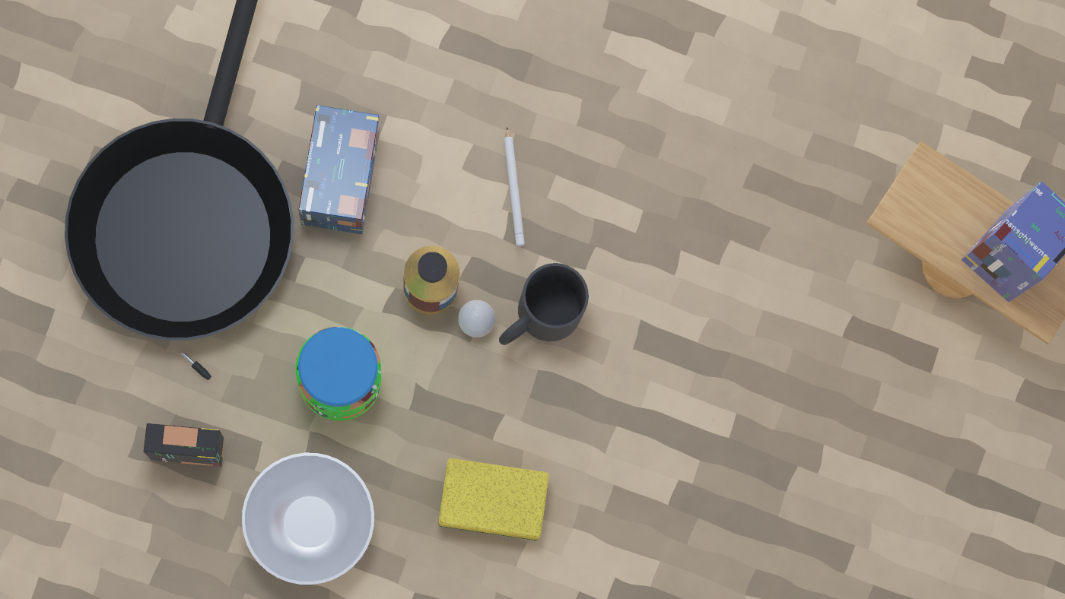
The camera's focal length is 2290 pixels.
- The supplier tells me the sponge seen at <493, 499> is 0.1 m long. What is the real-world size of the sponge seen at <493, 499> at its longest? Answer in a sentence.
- The overall length of the sponge seen at <493, 499> works out to 0.1 m.
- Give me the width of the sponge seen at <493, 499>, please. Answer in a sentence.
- The true width of the sponge seen at <493, 499> is 0.07 m.
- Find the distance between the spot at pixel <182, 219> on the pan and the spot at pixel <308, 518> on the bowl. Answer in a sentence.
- The vector from the spot at pixel <182, 219> on the pan to the spot at pixel <308, 518> on the bowl has a length of 0.33 m.
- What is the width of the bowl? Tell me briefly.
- Edge to edge, the bowl spans 0.13 m.
